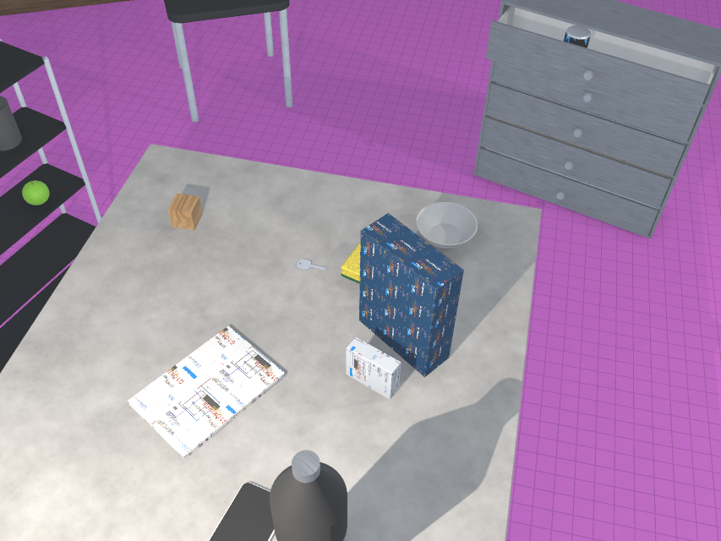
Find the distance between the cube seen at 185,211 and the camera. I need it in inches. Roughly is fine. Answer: The z-distance from the camera to the cube seen at 185,211 is 57 inches.
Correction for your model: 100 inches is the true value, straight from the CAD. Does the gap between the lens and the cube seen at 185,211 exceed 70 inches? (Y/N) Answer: Y
